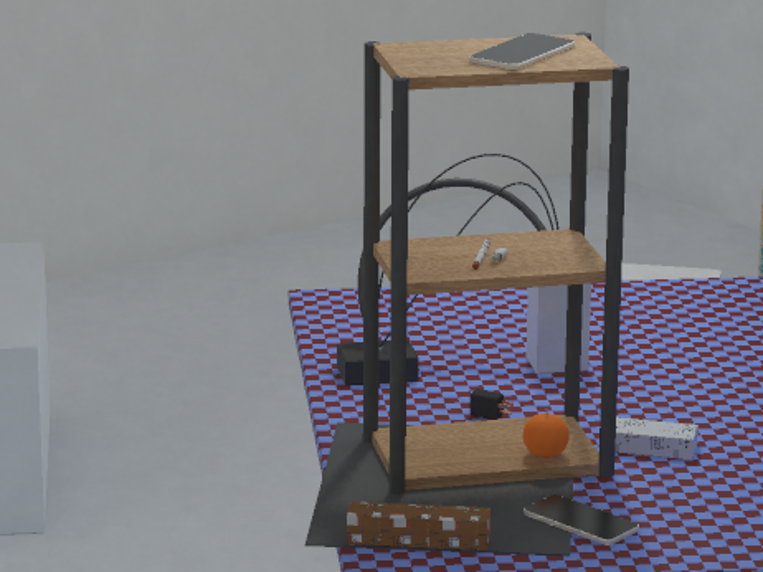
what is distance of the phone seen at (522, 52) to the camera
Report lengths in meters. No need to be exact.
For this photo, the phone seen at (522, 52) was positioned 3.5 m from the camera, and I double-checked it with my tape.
3.5 m.
